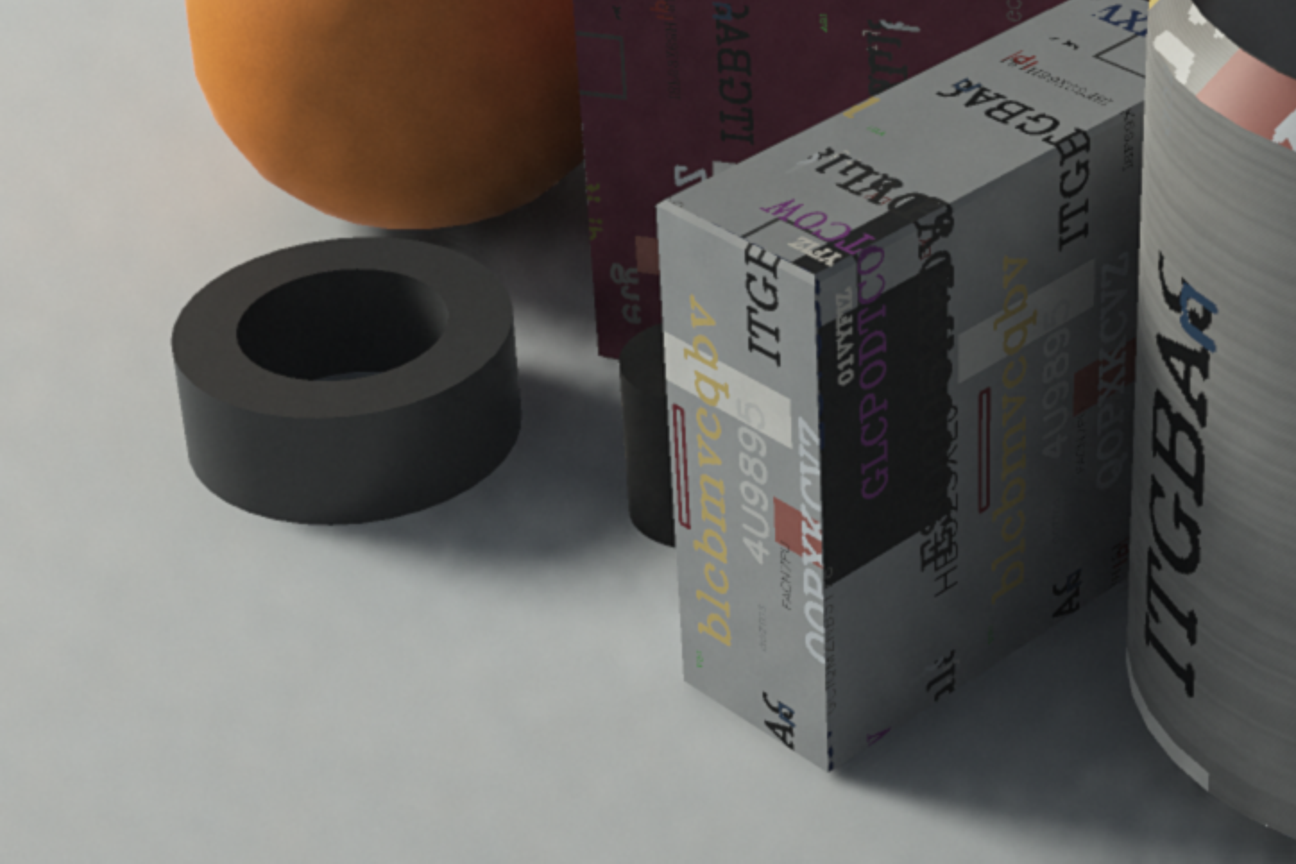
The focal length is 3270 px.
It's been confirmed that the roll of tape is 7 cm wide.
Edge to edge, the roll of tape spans 7 cm.
